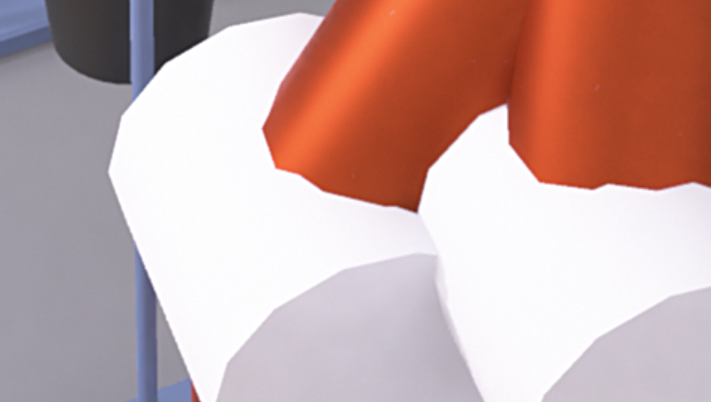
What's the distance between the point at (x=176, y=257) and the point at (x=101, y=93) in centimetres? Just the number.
35.2
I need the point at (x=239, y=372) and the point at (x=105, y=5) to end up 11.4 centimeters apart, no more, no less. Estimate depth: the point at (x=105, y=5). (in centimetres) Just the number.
123.7
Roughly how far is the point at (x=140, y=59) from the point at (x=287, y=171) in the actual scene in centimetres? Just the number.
10.7
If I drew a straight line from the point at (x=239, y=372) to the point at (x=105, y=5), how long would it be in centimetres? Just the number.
21.5
